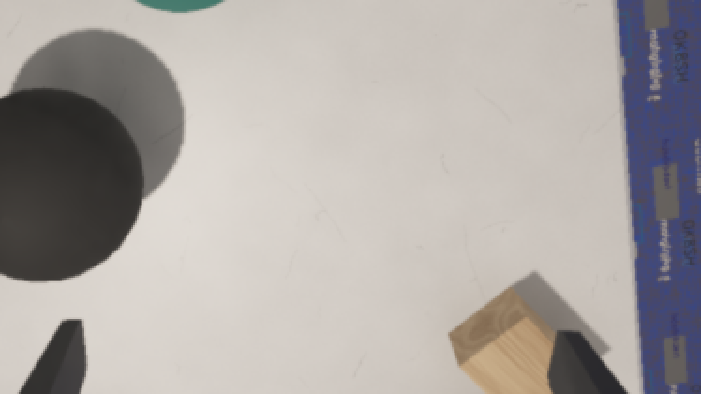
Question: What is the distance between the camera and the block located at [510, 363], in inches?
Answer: 9.4

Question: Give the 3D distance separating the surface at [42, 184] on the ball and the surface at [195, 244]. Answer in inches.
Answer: 2.9

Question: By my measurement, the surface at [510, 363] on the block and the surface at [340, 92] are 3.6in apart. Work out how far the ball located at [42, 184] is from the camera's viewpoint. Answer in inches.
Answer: 6.3

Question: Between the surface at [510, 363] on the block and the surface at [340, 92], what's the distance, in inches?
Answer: 3.6

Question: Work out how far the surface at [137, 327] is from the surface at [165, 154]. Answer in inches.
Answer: 2.4

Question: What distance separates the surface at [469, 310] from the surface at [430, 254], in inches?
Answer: 0.9

